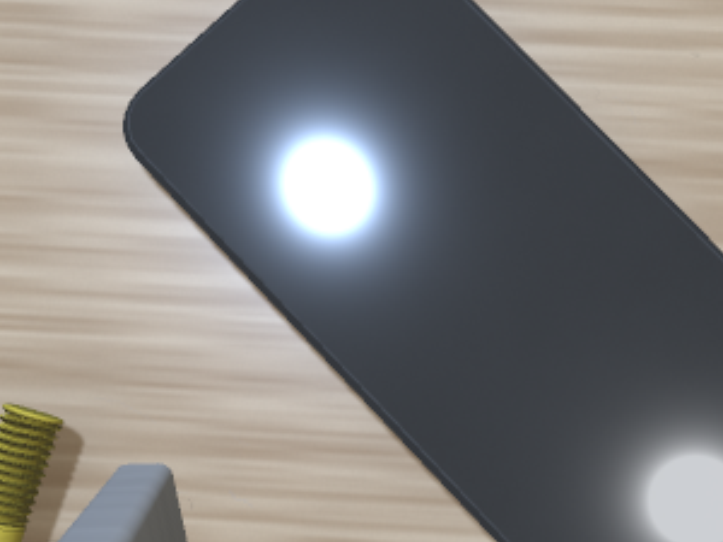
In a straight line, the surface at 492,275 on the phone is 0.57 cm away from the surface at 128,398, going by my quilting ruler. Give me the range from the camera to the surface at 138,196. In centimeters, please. 20.8 cm.
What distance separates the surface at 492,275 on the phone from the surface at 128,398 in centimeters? 0.57 cm can't be right. It looks like about 7.9 cm.
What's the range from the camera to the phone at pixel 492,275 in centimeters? 18.7 cm.
